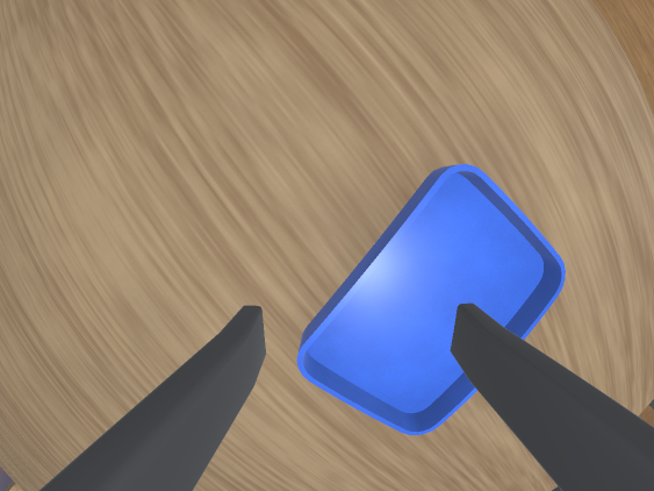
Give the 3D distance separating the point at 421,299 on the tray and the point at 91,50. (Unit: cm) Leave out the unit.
25
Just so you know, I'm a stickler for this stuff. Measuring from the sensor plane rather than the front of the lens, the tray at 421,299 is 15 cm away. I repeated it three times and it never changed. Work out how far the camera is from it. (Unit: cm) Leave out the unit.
15
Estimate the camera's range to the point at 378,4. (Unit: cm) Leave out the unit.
12
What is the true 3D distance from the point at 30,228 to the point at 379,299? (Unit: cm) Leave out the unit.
24
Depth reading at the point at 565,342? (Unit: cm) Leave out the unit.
16
